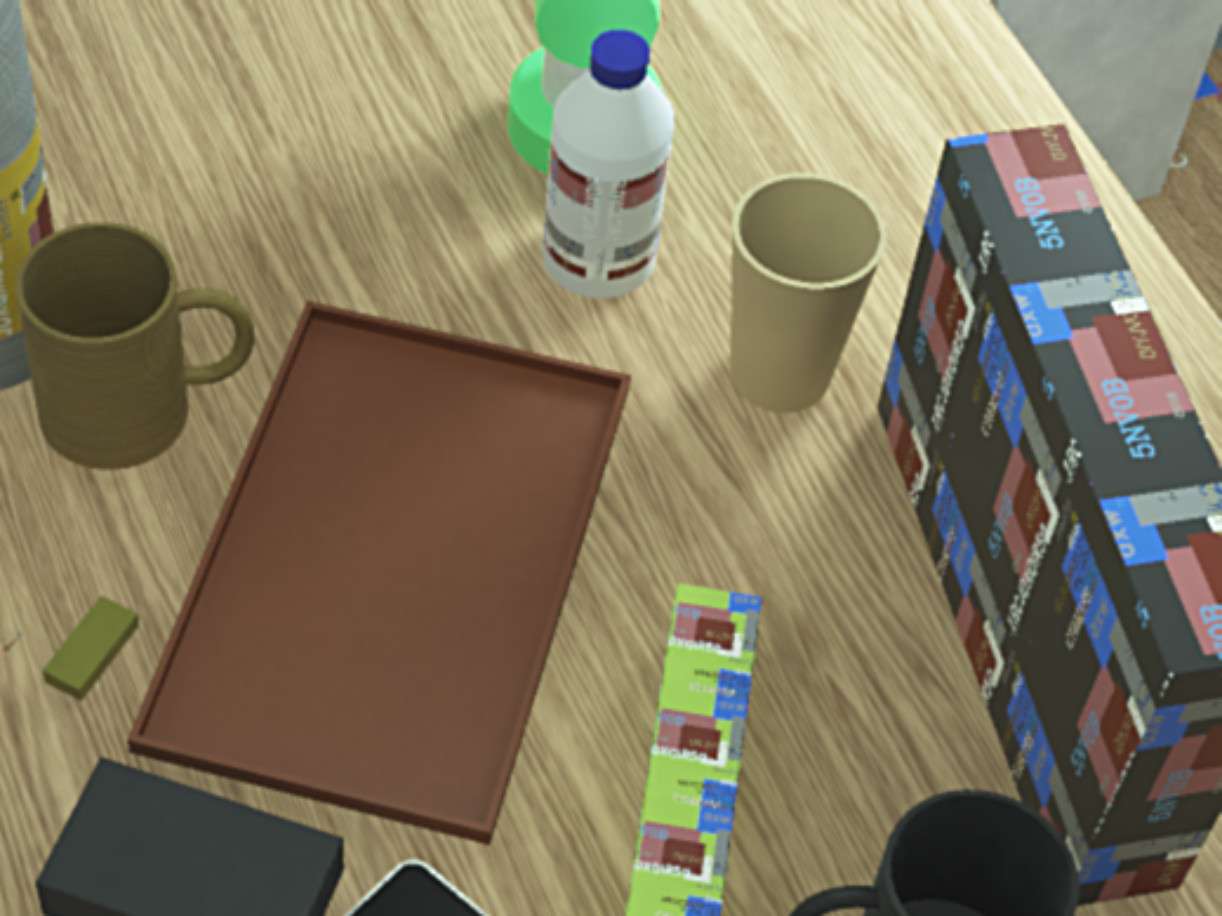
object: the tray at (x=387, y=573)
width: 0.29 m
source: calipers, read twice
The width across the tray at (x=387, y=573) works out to 0.29 m.
